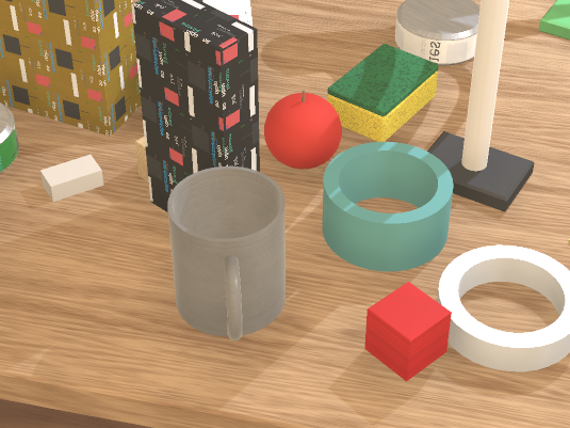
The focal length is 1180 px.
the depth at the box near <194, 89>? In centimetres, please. 83
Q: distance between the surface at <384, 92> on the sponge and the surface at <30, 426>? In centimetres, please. 94
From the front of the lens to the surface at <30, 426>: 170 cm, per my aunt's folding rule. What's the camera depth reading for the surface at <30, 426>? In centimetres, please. 170
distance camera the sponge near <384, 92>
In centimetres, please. 100
